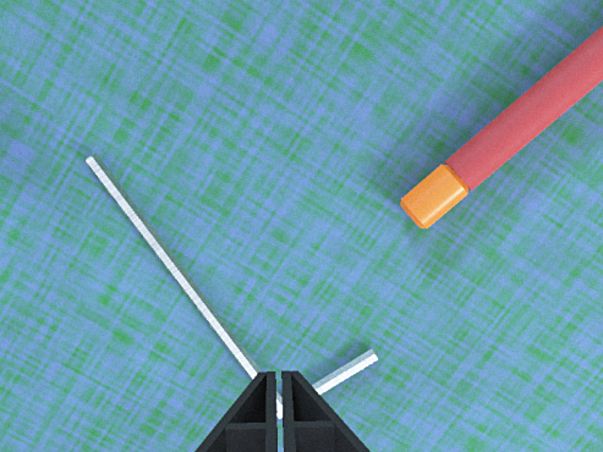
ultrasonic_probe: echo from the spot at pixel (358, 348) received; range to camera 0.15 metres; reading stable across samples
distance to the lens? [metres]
From what you told me, 0.15 metres.
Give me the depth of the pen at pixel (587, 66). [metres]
The depth is 0.128 metres.
